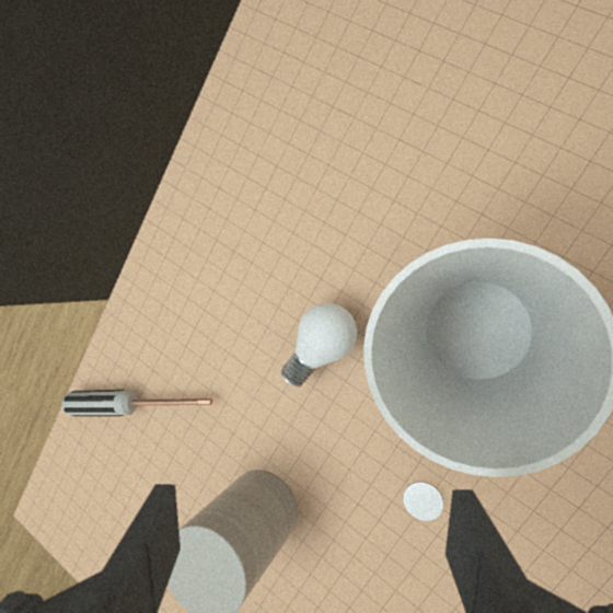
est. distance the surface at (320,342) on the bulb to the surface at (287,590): 18.4 cm
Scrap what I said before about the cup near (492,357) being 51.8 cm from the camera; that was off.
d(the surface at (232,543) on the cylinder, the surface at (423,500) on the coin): 11.4 cm
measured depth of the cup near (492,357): 24.5 cm
